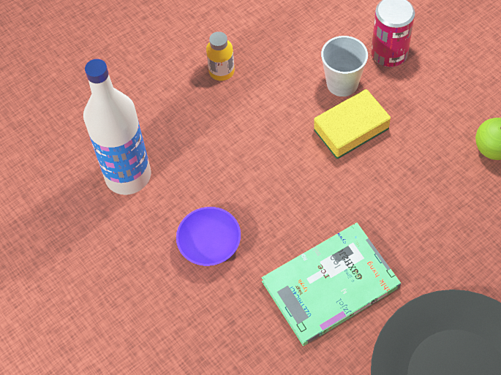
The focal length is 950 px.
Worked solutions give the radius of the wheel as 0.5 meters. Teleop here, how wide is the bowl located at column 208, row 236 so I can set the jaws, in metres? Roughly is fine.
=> 0.1
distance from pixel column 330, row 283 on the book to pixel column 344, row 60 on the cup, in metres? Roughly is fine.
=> 0.4
